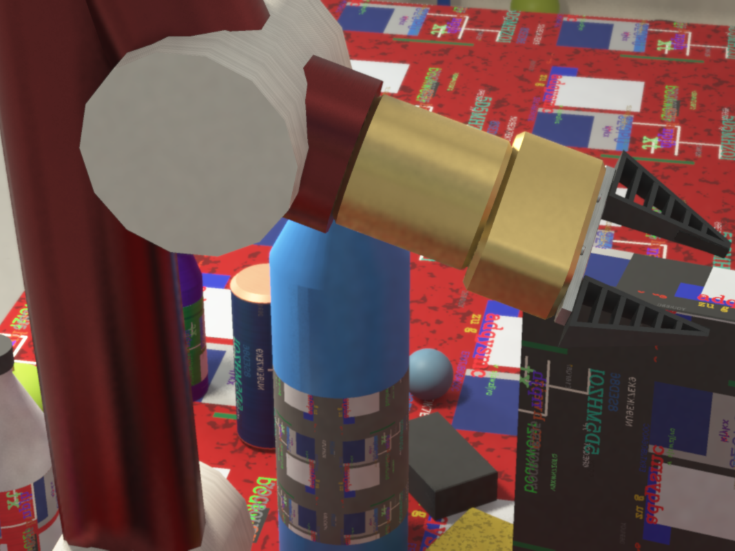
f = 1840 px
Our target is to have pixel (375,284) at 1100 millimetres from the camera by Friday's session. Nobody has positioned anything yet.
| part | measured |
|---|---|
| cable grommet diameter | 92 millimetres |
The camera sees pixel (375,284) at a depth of 1117 millimetres.
